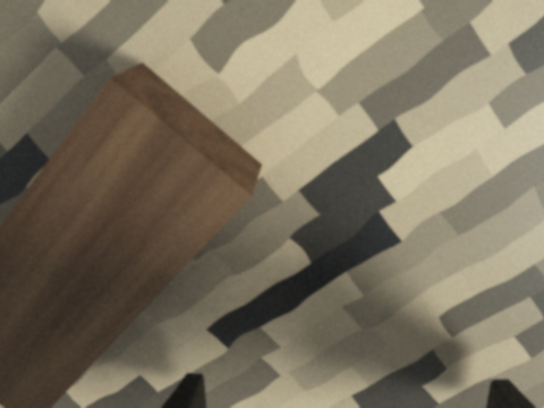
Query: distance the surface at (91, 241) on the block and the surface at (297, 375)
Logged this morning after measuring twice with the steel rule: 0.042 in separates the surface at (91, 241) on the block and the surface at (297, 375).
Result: About 3 in, going by the photo. Is 0.042 in a typo?
